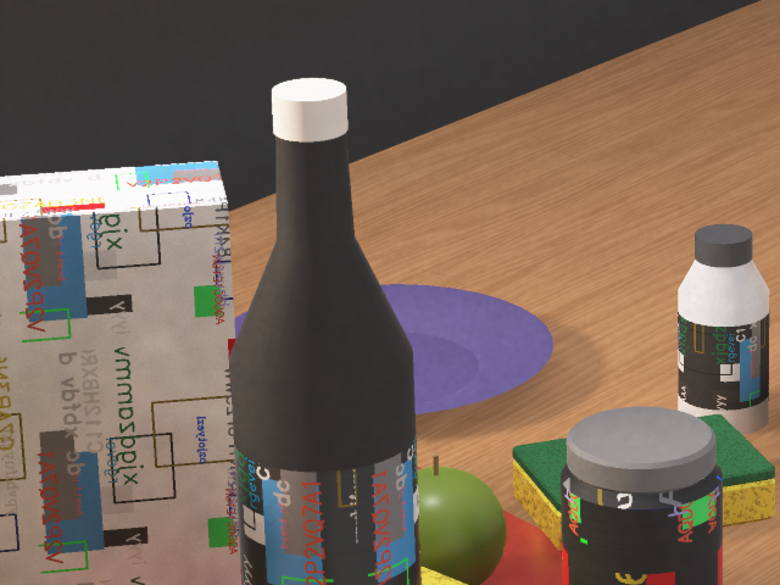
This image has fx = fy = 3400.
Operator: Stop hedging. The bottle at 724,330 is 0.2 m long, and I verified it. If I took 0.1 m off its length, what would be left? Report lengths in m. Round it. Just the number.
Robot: 0.1
